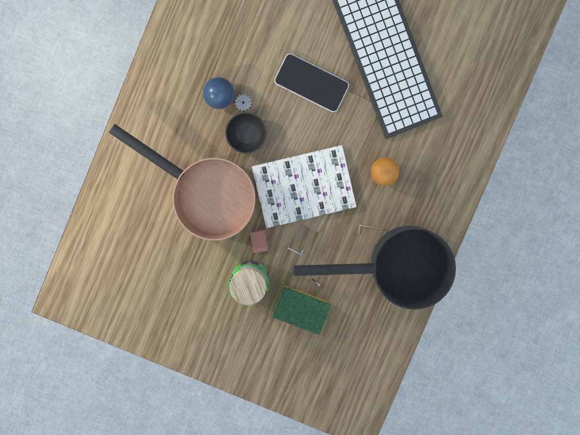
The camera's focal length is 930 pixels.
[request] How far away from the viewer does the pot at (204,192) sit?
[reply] 6.6 feet
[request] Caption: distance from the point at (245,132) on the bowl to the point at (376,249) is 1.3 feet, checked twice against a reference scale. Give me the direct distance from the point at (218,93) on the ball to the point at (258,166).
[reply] 0.6 feet
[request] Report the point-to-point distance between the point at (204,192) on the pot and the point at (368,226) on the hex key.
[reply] 1.3 feet
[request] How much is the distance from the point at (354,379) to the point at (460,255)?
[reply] 3 feet
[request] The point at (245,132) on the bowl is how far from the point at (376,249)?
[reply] 1.3 feet
